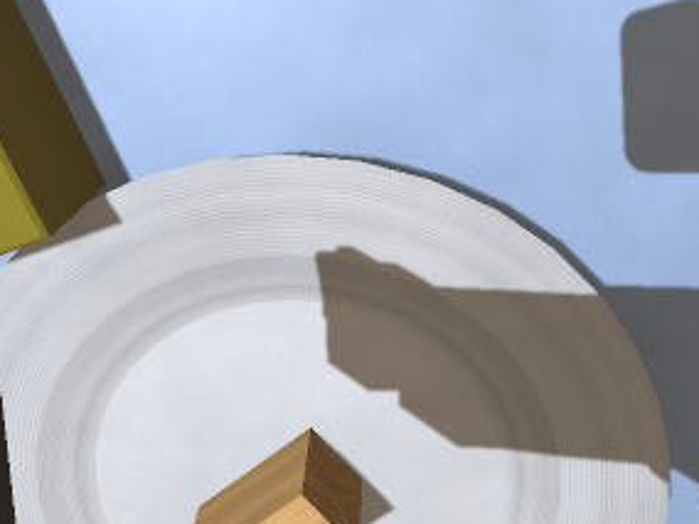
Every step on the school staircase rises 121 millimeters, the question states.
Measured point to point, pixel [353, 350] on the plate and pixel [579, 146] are 104 millimeters apart.
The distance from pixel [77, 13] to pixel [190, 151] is 55 millimeters.
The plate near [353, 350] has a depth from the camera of 277 millimeters.
